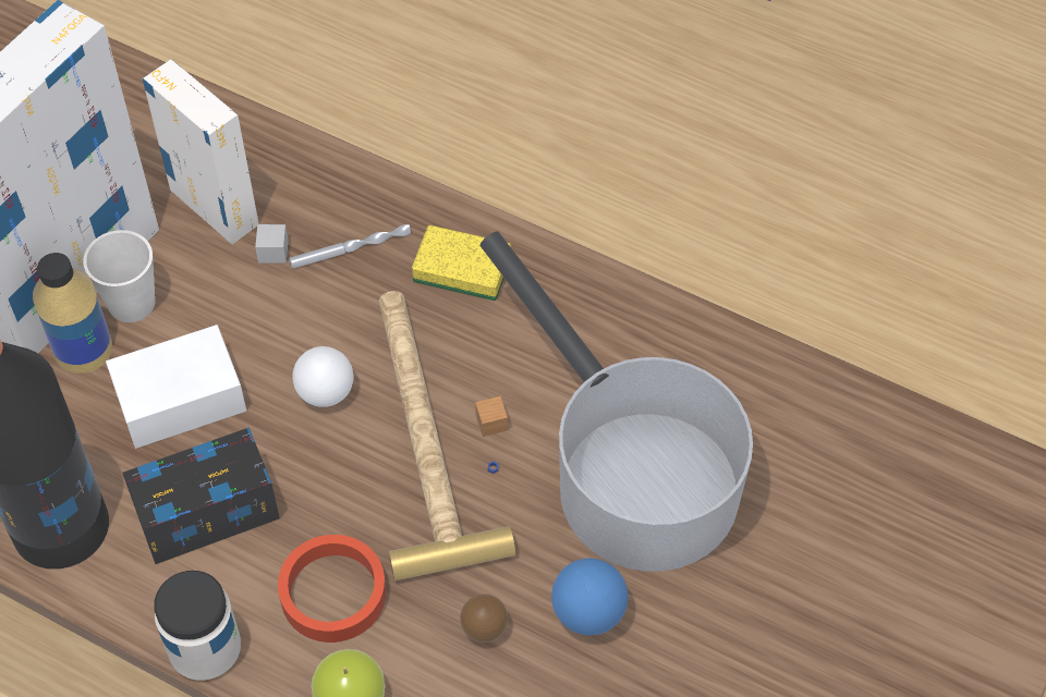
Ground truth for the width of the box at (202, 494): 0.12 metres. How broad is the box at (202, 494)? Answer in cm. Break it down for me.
True size = 12.0 cm, as given
No estimate is needed, so the answer is 12.0 cm.
